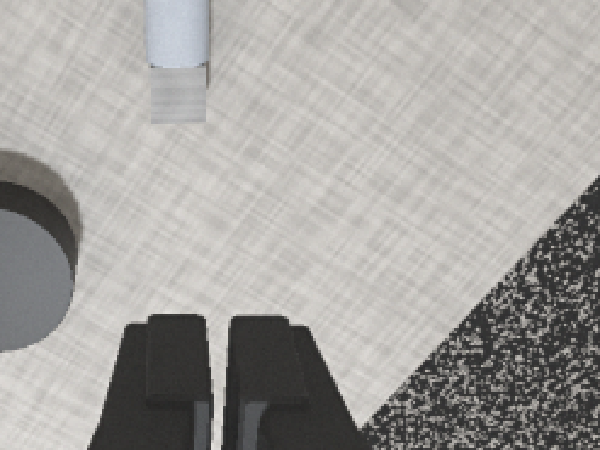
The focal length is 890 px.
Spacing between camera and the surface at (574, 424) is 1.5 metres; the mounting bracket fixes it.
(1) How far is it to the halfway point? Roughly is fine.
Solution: Going by the figure you gave, it's 0.75 metres.
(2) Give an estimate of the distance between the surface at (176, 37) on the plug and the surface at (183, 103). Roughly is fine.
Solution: 0.02 metres
